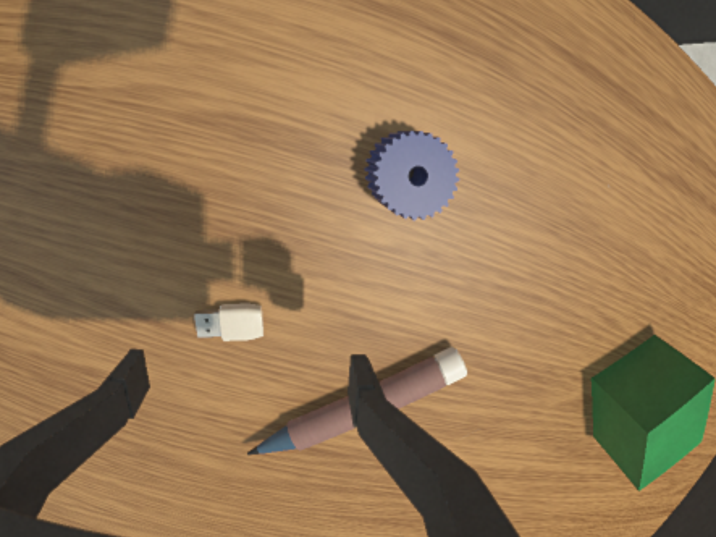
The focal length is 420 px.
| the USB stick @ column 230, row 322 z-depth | 17.9 centimetres. |
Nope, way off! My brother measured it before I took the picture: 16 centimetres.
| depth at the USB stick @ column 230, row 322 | 16 centimetres. |
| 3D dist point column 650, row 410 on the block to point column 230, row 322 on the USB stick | 21.3 centimetres. |
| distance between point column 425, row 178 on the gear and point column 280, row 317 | 8.1 centimetres. |
